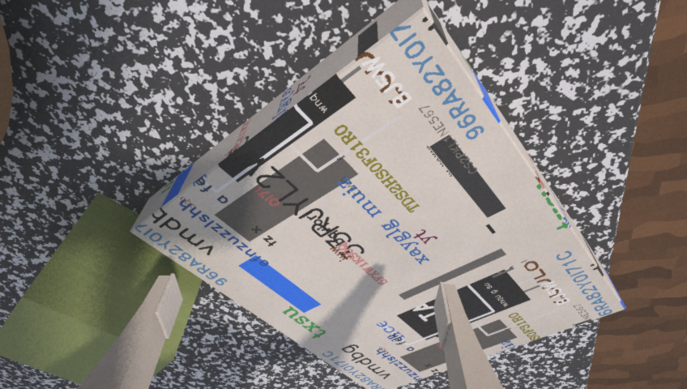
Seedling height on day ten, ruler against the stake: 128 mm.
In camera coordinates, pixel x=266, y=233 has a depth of 177 mm.
